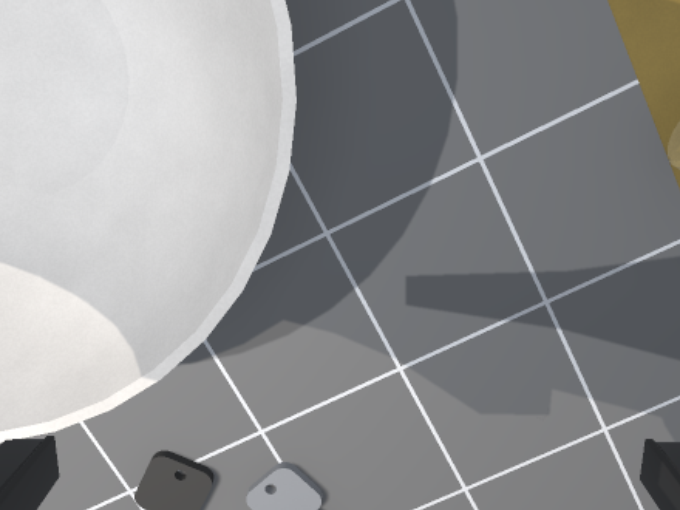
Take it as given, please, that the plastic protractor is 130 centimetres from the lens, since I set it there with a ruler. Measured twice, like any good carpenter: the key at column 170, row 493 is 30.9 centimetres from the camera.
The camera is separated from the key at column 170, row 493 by 30.9 centimetres.
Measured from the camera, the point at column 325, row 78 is 25.3 centimetres away.
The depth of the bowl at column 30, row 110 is 25.5 centimetres.
